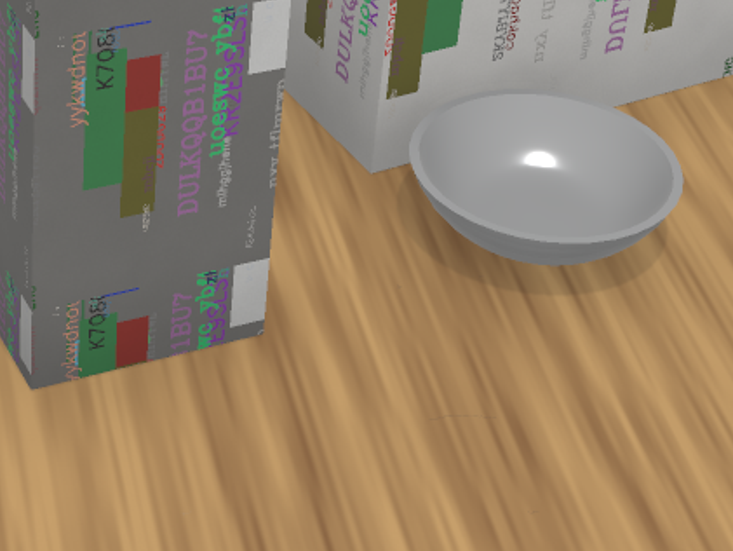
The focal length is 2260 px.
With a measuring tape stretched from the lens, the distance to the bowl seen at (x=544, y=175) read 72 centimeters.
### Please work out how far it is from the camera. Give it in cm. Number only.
72

